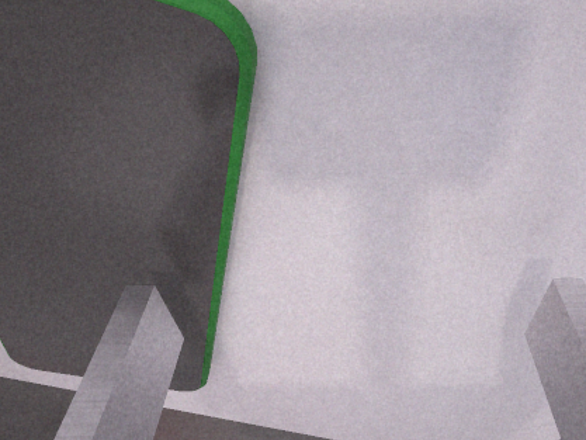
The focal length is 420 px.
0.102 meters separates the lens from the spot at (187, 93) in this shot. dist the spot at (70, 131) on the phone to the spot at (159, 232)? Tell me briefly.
I get 0.036 meters.
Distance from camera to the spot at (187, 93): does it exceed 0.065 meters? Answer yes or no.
yes
